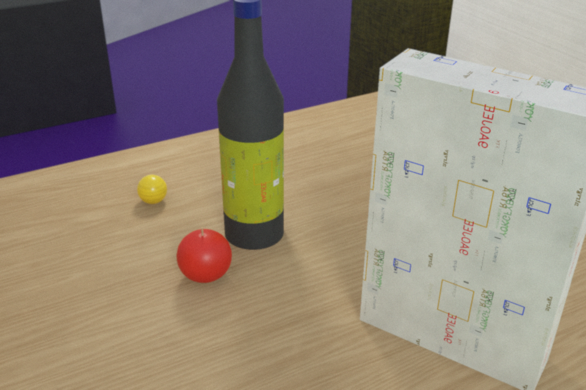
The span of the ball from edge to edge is 38 mm.
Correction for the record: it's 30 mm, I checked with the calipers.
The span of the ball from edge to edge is 30 mm.
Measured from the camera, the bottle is 590 mm away.
